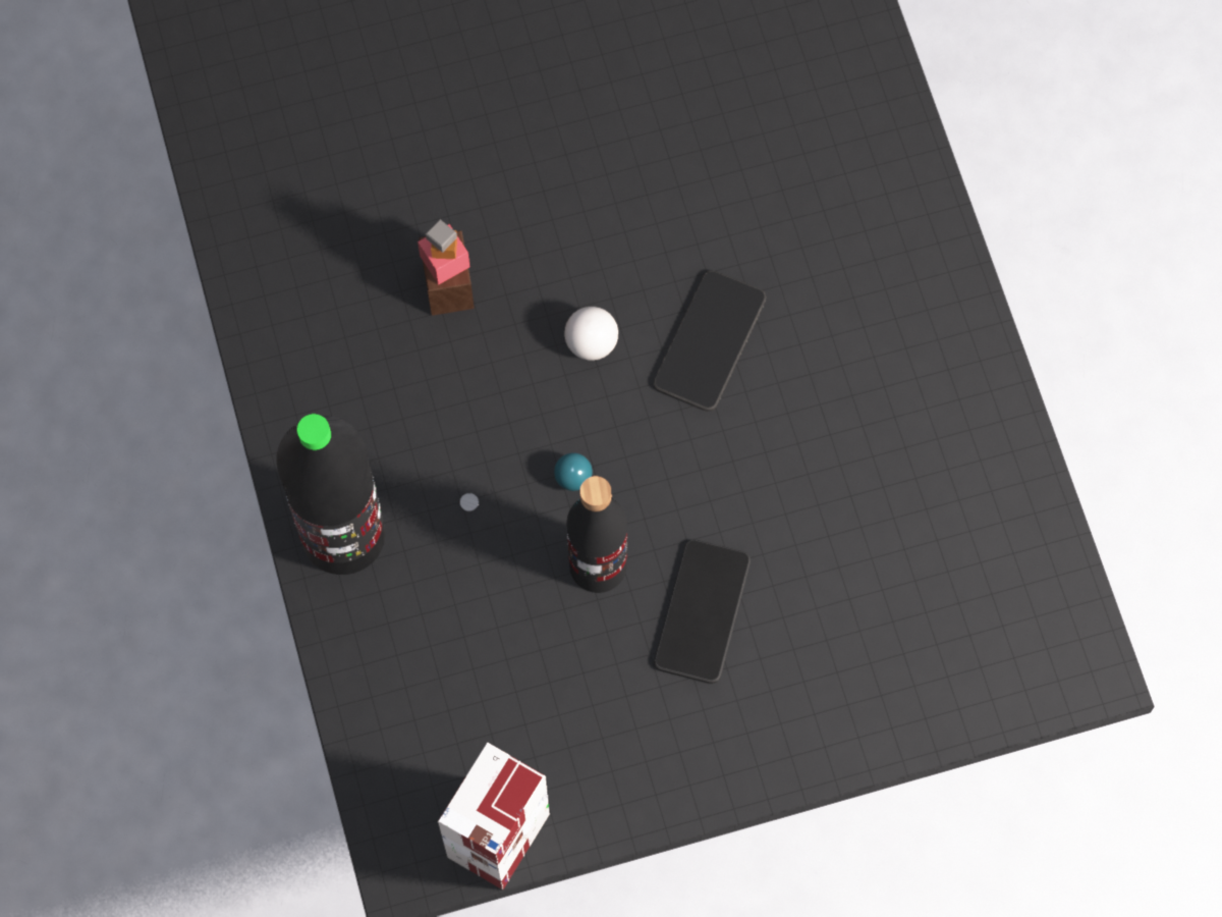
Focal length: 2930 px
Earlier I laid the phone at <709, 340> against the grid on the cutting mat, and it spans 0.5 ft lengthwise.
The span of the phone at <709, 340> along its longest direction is 0.5 ft.
